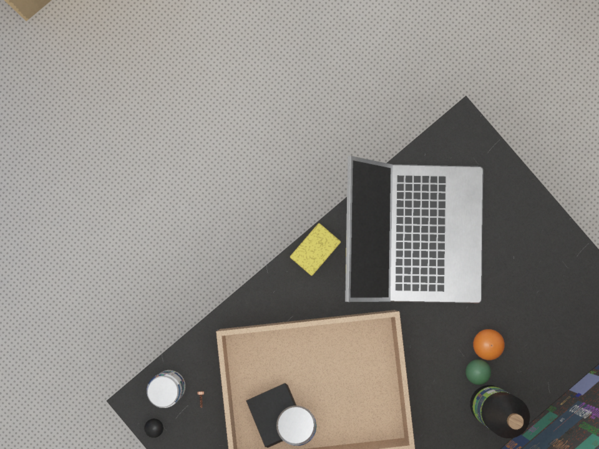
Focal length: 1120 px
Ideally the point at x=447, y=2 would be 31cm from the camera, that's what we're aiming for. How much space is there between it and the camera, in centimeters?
324
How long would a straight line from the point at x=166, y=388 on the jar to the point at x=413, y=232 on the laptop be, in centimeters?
66
